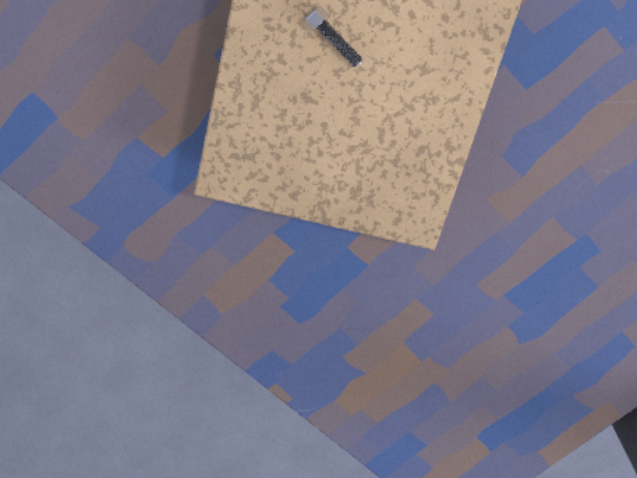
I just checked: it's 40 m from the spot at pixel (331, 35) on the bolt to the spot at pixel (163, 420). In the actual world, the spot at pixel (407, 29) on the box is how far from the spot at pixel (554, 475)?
About 44.2in
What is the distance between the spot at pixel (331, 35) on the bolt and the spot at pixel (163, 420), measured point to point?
Roughly 40in. The 40 m figure must have the wrong number or unit.
